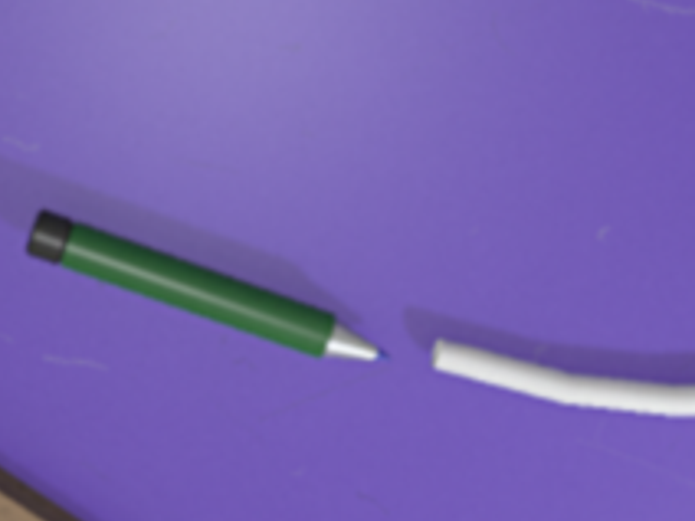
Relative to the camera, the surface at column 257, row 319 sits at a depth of 321 millimeters.
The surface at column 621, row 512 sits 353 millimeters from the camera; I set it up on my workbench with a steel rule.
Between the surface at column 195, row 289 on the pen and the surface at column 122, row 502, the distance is 60 millimeters.
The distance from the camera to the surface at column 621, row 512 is 353 millimeters.
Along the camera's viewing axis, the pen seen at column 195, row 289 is 319 millimeters out.
